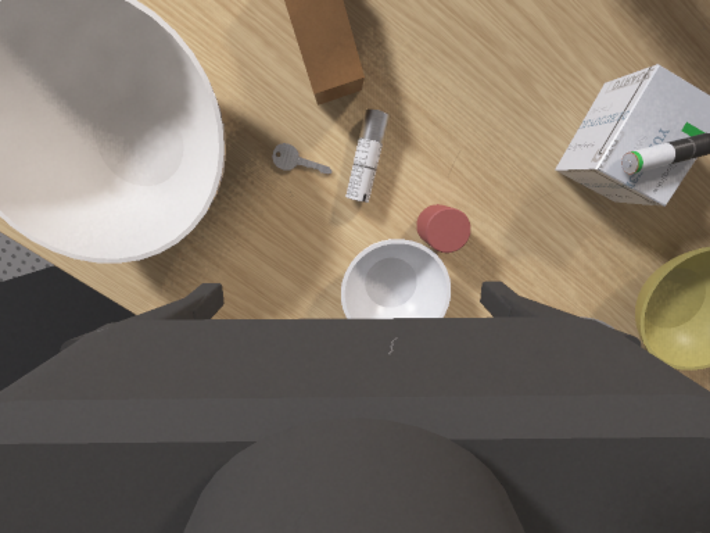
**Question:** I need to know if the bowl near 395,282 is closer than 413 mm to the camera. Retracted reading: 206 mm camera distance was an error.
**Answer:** yep

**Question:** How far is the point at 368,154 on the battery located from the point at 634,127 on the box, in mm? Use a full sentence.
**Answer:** A straight line from the point at 368,154 on the battery to the point at 634,127 on the box would be 176 mm long.

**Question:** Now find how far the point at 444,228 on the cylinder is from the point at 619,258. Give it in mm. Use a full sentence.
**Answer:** From the point at 444,228 on the cylinder to the point at 619,258 it is 171 mm.

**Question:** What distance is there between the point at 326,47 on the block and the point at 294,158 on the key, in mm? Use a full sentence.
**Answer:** A string stretched from the point at 326,47 on the block to the point at 294,158 on the key would measure 79 mm.

